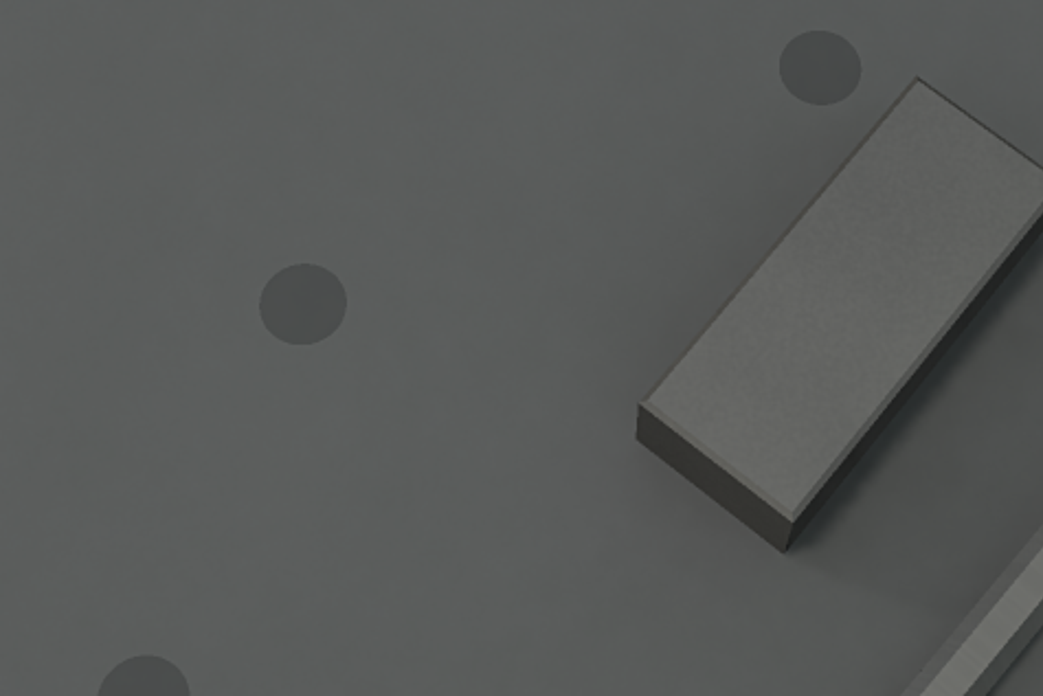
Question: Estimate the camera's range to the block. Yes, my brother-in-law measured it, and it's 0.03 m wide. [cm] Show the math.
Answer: Real size ≈ 3.0 cm (given)
Edge pixels: (771, 247), (927, 372)
Size in pixels = sqrt((927 - 771)^2 + (372 - 247)^2) = 200 px
Focal length ≈ 2610 px
Depth = focal length * real size / size in pixels = 2610 * 3.0 / 200 = 39.1 cm
